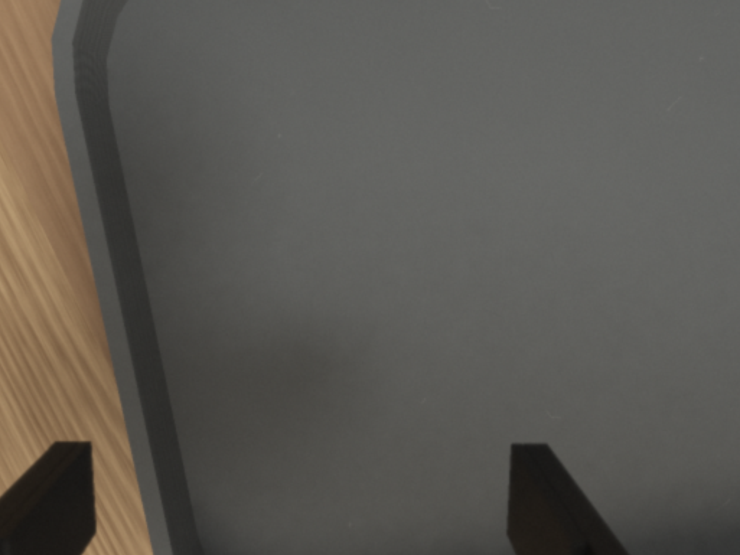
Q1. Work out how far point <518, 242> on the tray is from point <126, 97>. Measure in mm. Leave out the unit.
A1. 162

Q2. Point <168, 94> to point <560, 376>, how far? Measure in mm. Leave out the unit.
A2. 189

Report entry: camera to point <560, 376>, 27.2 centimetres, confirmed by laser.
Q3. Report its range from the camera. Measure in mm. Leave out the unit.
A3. 272

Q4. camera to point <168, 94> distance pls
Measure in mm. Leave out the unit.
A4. 253

